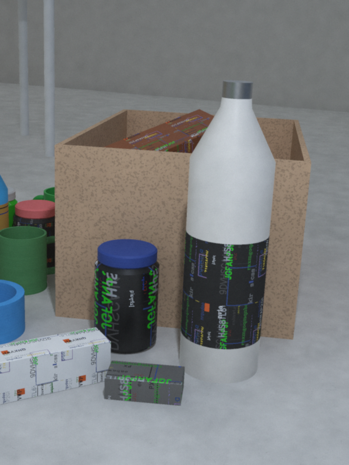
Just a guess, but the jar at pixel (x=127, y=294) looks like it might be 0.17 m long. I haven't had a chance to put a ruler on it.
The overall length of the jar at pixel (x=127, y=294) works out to 0.132 m.
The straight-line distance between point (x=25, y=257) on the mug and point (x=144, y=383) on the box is 0.32 m.
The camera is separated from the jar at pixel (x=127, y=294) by 0.756 m.
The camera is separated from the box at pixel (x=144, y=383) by 0.677 m.
